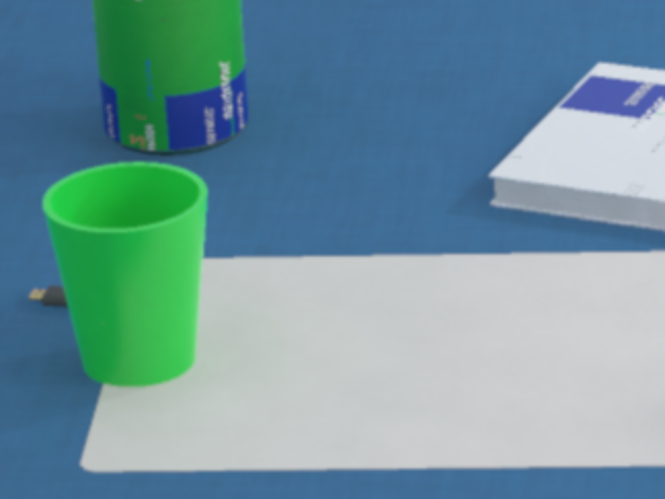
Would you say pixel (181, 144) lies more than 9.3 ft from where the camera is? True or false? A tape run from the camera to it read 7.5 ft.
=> false
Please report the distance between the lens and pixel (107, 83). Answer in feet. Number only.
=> 7.5
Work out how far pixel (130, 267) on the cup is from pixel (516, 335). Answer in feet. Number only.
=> 0.8
